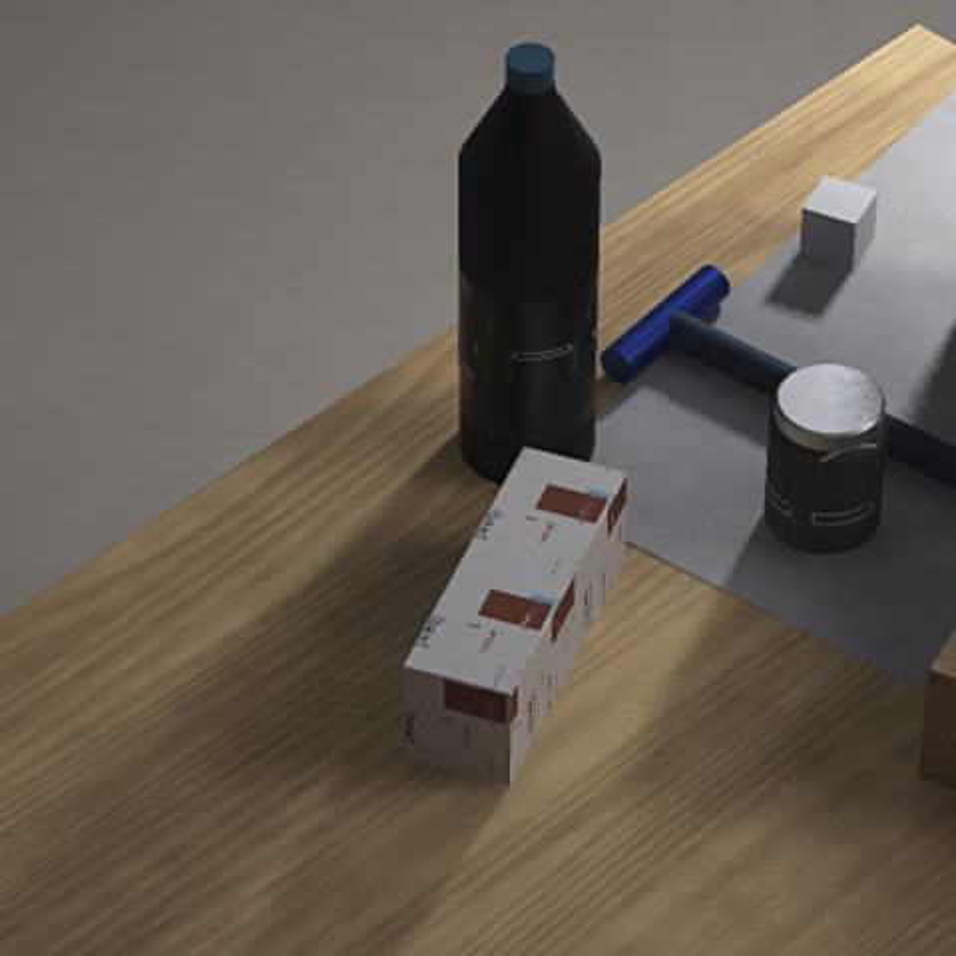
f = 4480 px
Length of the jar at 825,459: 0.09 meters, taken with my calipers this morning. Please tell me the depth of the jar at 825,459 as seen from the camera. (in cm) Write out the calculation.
Physical size ≈ 9.0 cm (given)
Endpoints: (818, 553), (833, 364)
Size in the image = √((833 − 818)² + (553 − 364)²) = 190 px
Distance = focal length × physical size ÷ size in the image = 4480 × 9.0 ÷ 190 = 212.2 cm
